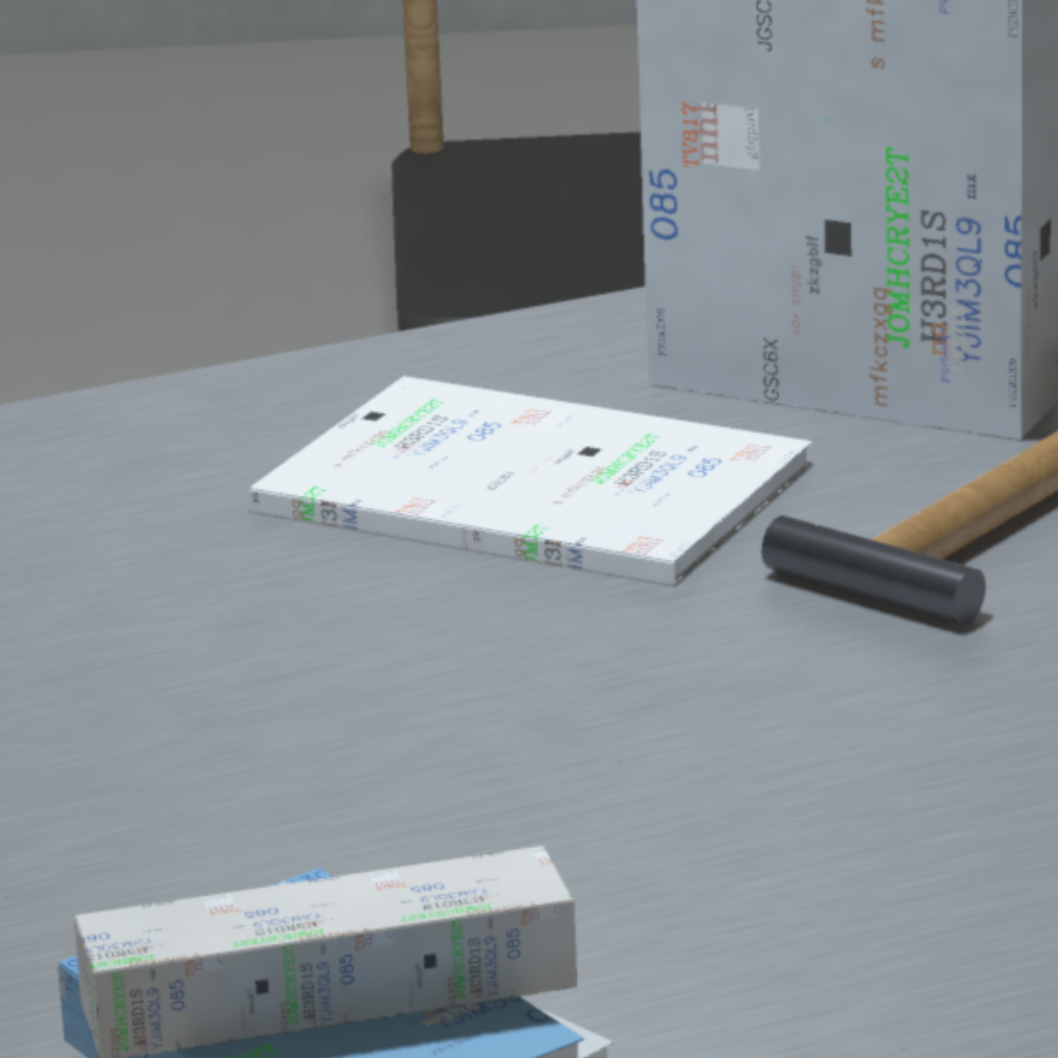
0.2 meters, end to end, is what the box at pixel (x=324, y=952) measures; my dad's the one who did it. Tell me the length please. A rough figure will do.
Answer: That's given as 0.2 meters.
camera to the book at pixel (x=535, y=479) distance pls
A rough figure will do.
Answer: That's 2.6 meters.
